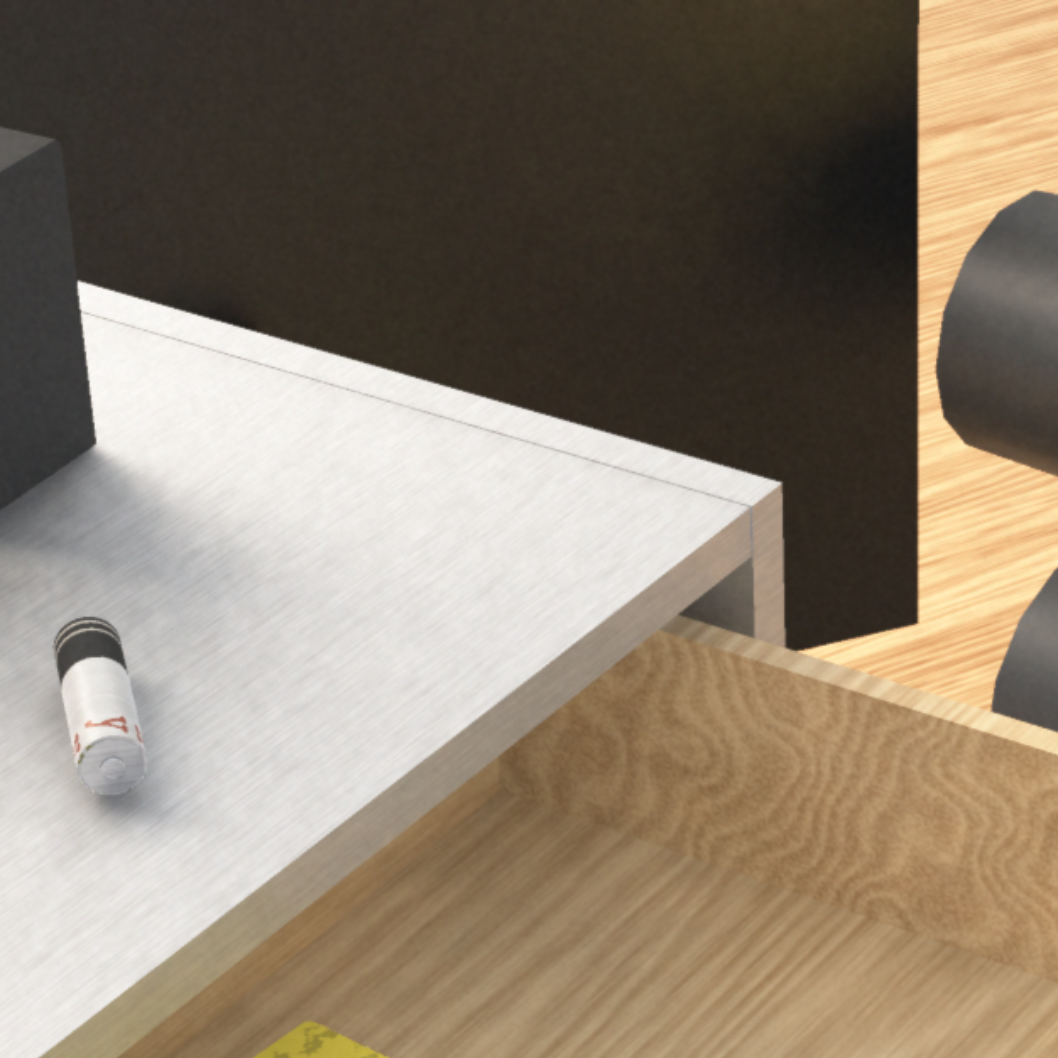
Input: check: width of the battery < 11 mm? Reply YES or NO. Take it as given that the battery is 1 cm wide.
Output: YES
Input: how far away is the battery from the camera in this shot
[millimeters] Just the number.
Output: 589
